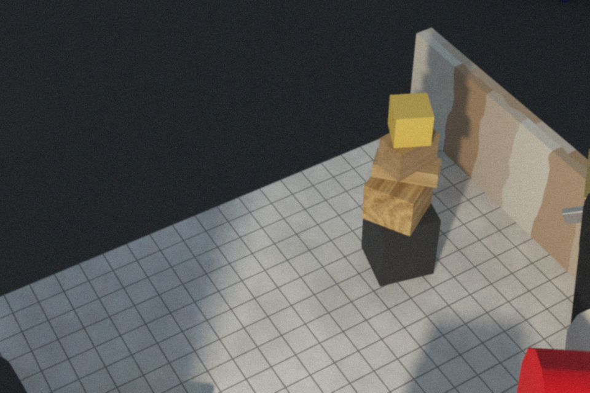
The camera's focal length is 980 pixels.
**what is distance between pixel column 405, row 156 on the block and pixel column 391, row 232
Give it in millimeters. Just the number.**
87

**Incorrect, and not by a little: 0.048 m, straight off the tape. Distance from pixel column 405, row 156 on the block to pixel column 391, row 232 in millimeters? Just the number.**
48

